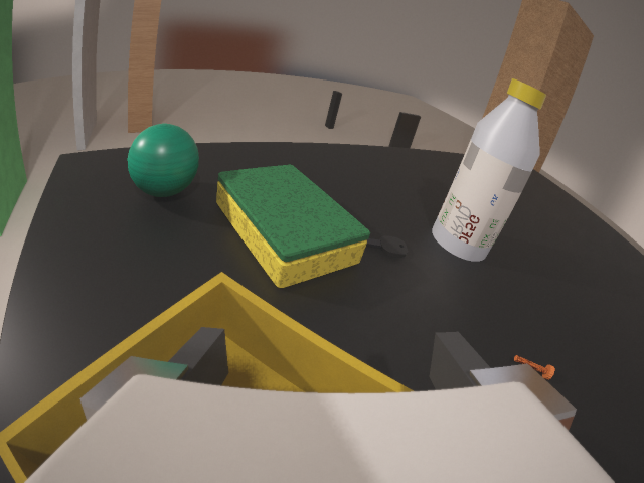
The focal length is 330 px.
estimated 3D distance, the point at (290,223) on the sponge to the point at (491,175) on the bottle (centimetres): 15
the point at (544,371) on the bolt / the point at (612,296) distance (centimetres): 22
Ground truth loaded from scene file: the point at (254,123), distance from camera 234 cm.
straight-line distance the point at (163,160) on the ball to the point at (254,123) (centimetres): 232
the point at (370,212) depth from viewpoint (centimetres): 29
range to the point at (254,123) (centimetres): 234
